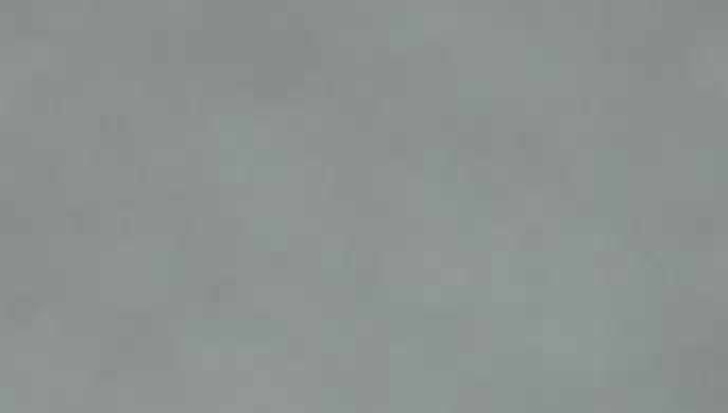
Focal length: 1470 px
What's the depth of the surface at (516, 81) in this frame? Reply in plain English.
Looks like 28.7 centimeters.

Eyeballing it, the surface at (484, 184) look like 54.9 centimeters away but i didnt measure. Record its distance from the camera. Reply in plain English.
The surface at (484, 184) sits about 29.5 centimeters away.

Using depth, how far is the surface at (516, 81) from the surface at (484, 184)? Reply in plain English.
Around 2.2 centimeters, point to point.

